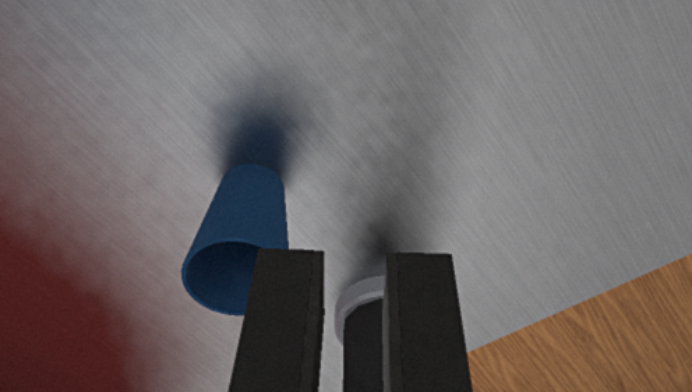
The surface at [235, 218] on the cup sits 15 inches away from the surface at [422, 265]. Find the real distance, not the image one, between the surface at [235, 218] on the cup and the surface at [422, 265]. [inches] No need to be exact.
15 inches
